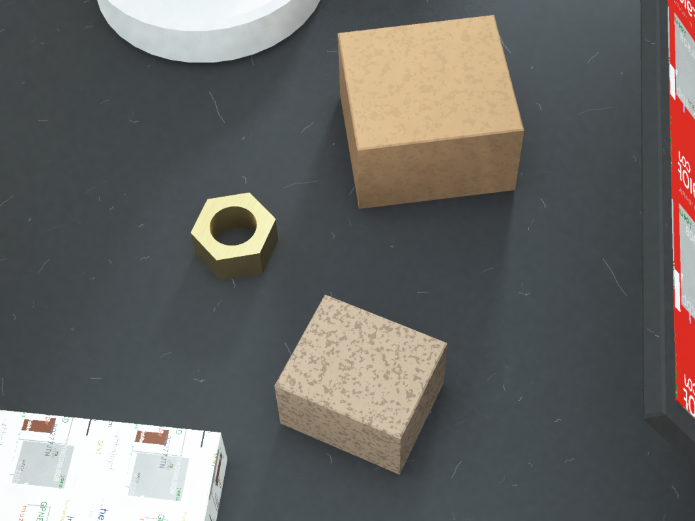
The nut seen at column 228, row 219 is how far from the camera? The depth is 67.1 centimetres.
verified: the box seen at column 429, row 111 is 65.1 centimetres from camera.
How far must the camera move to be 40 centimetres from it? Going by the figure you gave, it's 25.1 centimetres.
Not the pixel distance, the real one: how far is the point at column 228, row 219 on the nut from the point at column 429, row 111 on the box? Straight line: 12 centimetres.
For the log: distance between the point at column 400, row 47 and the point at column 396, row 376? 18.9 centimetres
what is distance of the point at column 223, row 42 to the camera That's 72.4 centimetres.
